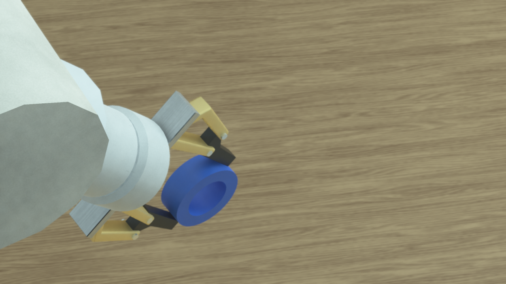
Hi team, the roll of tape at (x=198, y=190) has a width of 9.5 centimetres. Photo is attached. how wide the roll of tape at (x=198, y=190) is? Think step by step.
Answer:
Physical span = 9.5 cm, as given
Answer: 9.5 cm
